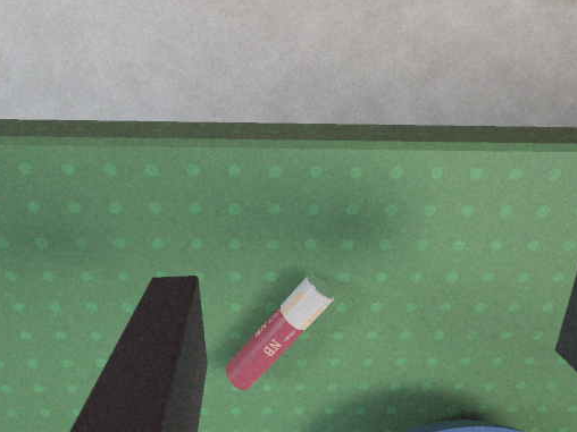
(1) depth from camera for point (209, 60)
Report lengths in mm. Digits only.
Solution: 824
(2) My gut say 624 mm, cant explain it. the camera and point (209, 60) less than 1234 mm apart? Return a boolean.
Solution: True
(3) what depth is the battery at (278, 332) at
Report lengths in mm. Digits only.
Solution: 123
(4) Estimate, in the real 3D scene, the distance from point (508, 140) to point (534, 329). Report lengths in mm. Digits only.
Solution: 68
